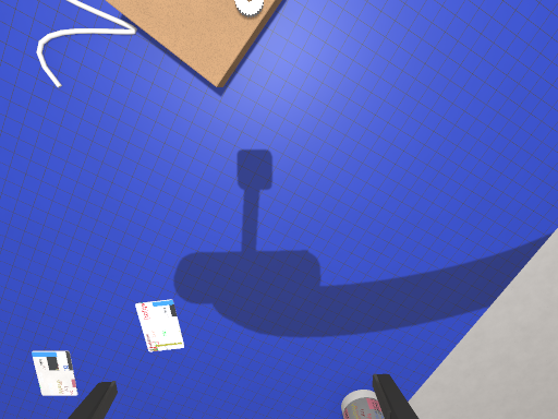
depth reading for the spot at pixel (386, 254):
47 cm.
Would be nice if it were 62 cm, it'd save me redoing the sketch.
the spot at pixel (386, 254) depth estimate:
47 cm.
